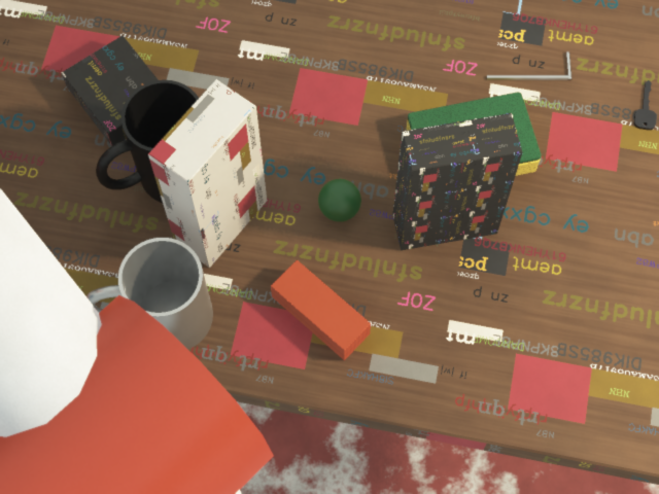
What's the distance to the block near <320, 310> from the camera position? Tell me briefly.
The range from the camera to the block near <320, 310> is 108.9 centimetres.
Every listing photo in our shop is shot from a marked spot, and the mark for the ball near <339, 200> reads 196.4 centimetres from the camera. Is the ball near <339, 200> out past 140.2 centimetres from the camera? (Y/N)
Y
